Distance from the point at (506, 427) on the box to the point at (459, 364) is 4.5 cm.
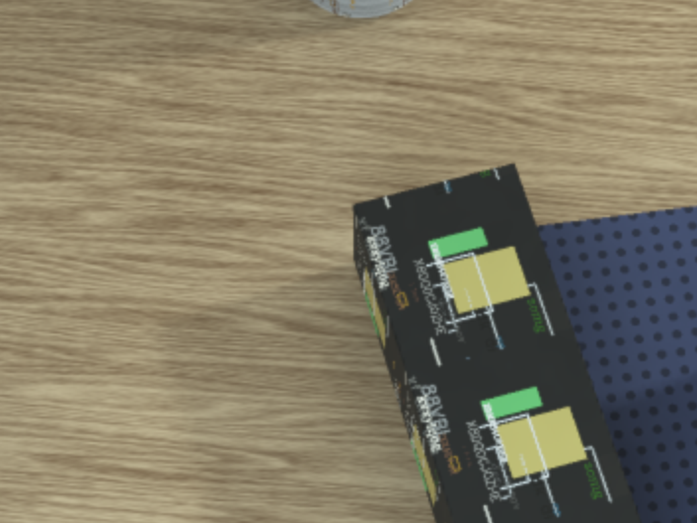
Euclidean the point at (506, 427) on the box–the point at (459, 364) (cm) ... 4.5
